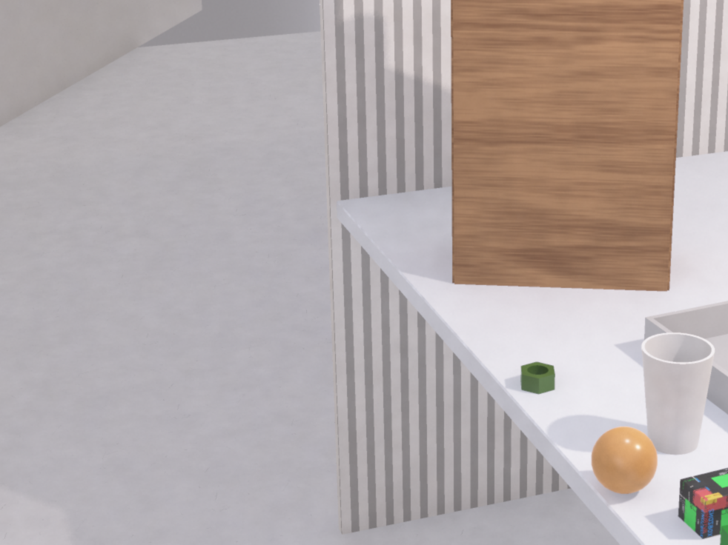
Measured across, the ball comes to 0.06 metres.
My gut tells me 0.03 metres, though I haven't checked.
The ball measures 0.06 metres across.
